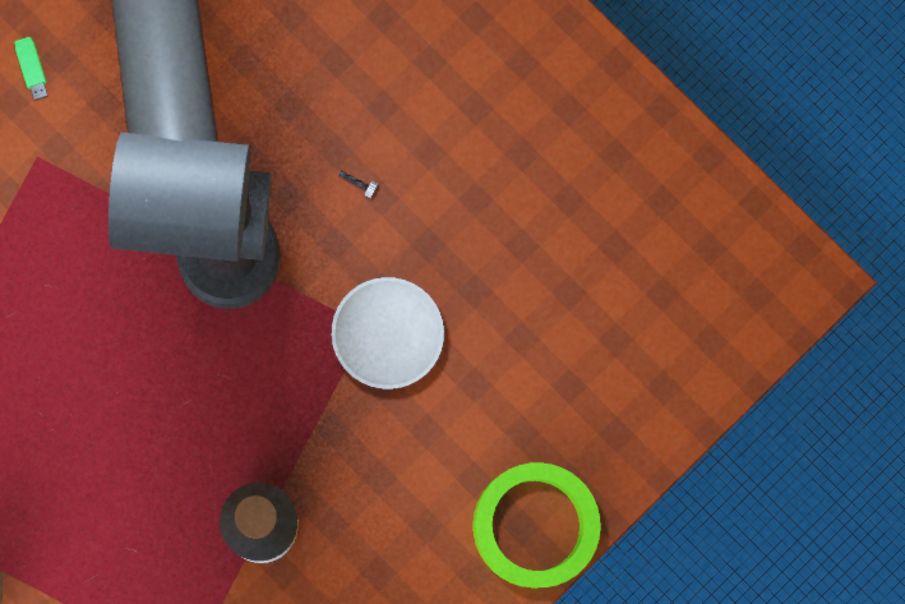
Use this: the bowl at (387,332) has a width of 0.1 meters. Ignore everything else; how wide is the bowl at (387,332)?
0.1 meters
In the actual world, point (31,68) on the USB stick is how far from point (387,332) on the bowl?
0.41 meters
